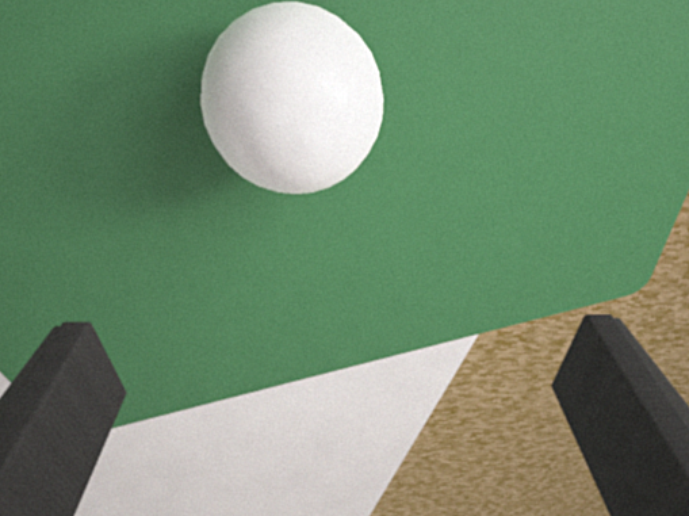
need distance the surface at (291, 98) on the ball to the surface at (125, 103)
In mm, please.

92

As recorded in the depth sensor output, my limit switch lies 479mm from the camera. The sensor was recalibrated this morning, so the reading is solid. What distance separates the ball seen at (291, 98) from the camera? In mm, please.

135

